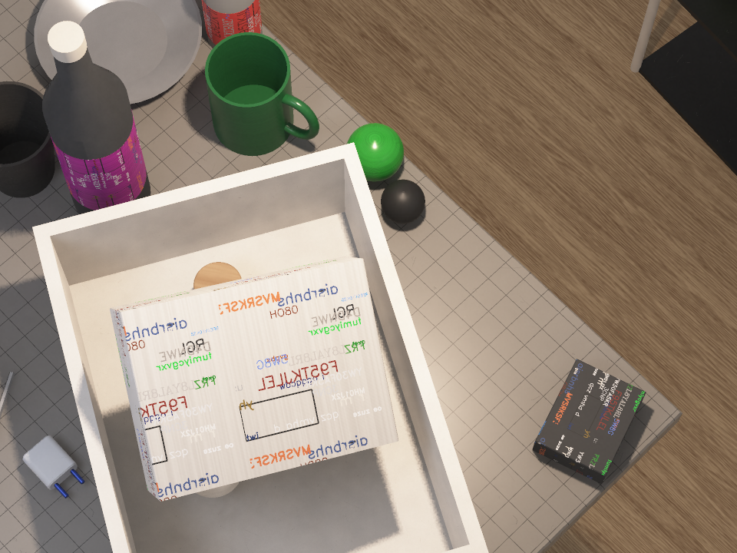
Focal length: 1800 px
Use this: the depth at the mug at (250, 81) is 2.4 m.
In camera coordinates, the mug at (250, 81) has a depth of 2.4 m.
